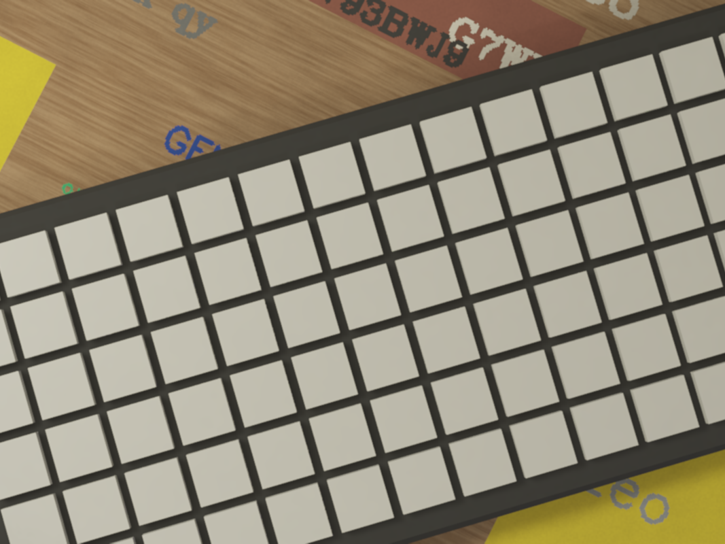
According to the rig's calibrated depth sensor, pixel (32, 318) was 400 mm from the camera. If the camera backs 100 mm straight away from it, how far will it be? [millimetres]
500 mm.

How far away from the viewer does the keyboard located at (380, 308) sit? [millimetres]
403 mm.

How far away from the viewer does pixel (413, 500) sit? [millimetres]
401 mm.

